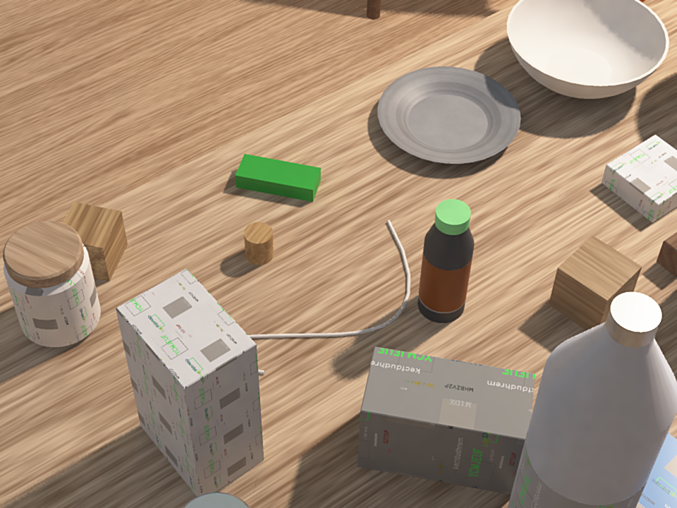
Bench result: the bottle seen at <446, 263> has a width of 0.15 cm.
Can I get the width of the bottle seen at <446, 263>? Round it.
Roughly 4 cm. The 0.15 cm figure must have the wrong number or unit.

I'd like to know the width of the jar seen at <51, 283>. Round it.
Roughly 7 cm

